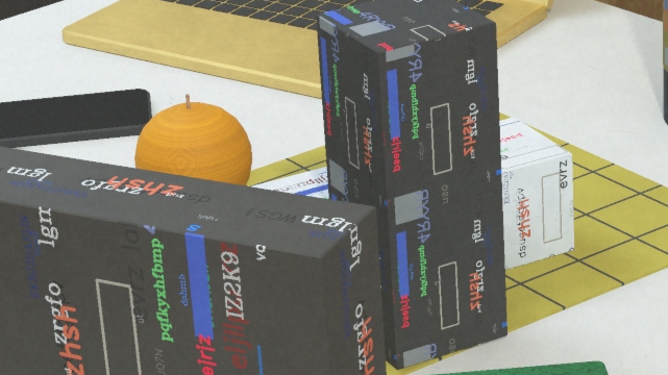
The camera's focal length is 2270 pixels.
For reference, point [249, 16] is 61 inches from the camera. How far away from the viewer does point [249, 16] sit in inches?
61 inches

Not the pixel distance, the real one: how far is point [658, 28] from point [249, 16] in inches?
Approx. 10.8 inches

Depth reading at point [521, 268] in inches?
Approx. 47.3 inches

